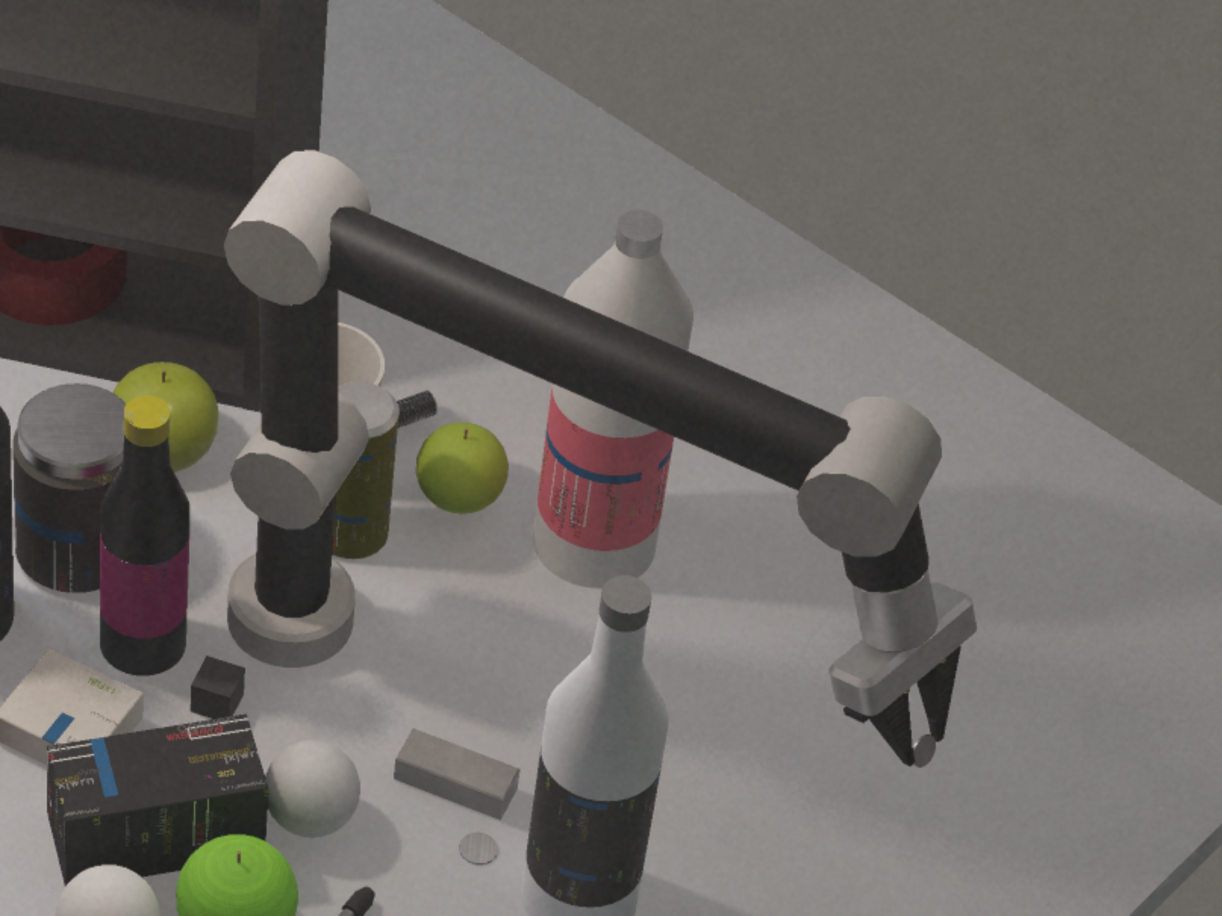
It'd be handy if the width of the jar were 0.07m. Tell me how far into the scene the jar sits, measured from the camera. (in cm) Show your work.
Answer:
Physical span ≈ 6.6 cm
Opposite edges: (13, 485), (106, 489)
Span in pixels = √((106 - 13)² + (489 - 485)²) = 93 px
Focal length ≈ 3710 px
Depth = focal length · physical span / span in pixels = 3710 · 6.6 / 93 = 263.3 cm
